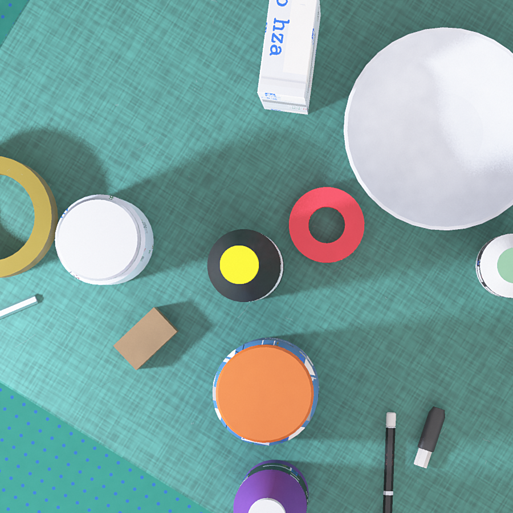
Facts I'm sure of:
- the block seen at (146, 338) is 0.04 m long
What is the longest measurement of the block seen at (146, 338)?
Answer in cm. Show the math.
Real span = 4.0 cm (given)
So the length is 4.0 cm.
